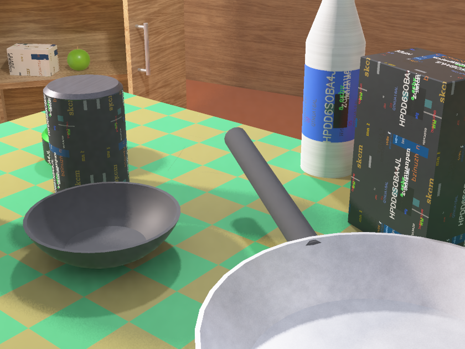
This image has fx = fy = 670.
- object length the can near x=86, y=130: 106 millimetres
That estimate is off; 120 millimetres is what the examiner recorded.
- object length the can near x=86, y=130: 120 millimetres
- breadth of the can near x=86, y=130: 80 millimetres
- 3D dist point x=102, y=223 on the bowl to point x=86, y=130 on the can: 98 millimetres
